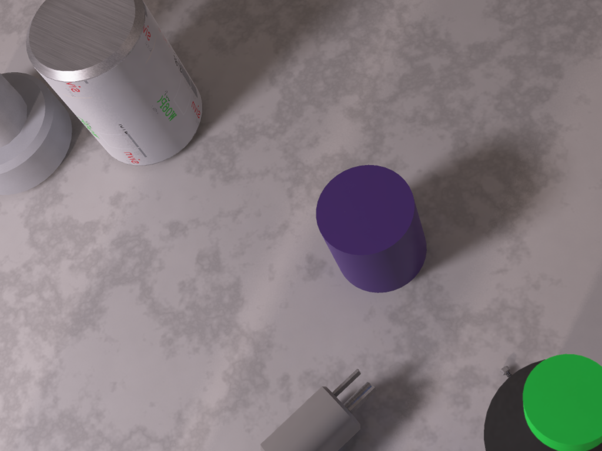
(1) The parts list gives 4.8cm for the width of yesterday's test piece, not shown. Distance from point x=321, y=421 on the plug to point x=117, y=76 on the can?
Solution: 22.4cm.
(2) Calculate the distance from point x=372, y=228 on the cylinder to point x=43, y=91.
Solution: 26cm.
